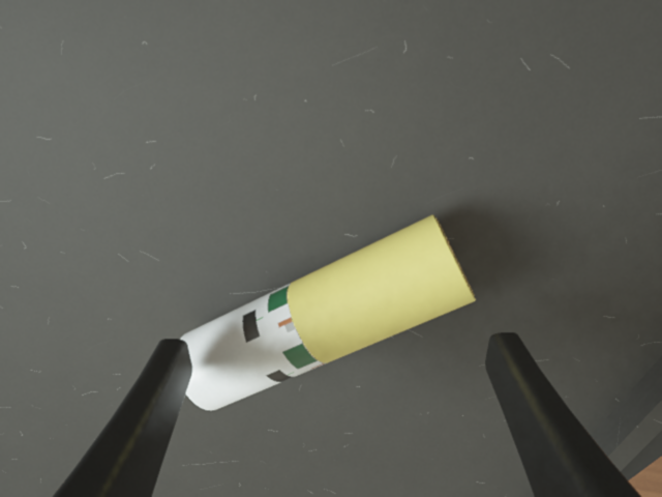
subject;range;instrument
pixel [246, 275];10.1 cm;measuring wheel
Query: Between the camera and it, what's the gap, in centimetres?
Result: 10.1 cm
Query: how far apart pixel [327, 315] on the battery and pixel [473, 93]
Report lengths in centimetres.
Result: around 4.9 cm
